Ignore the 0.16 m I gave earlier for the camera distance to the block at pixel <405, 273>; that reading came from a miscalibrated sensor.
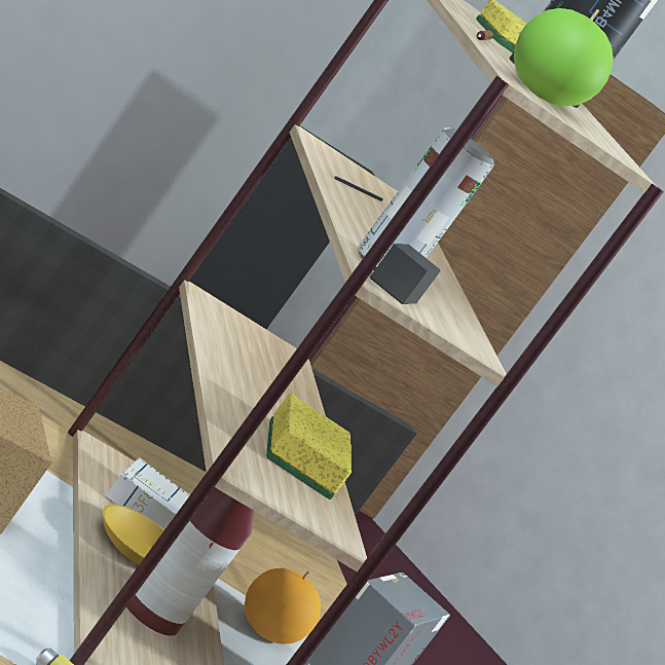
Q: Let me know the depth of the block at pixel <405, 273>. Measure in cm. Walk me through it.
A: Physical size ≈ 4.3 cm
Endpoints: (384, 258), (426, 289)
Apparent size = sqrt((426 - 384)^2 + (289 - 258)^2) = 52 px
Focal length ≈ 2150 px
Depth = focal length * physical size / apparent size = 2150 * 4.3 / 52 = 177.8 cm
